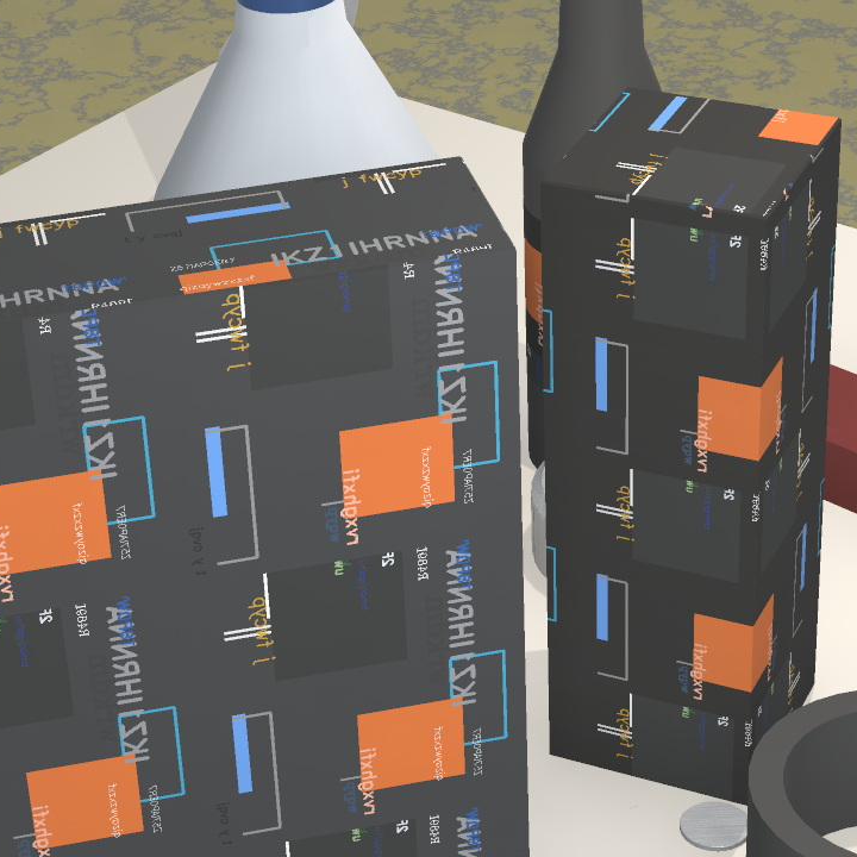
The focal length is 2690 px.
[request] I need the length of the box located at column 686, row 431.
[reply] It measures roughly 232 mm.
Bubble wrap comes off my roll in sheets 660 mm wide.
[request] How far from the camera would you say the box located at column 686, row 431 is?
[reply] I'd say 836 mm.
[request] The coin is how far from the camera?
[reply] It's about 890 mm away.
